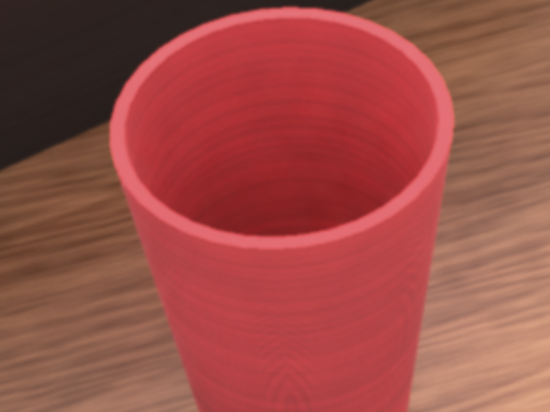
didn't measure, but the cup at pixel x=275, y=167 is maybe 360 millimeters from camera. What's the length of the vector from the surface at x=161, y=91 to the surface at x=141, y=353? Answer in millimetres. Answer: 95
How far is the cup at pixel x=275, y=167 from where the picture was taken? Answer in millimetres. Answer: 461
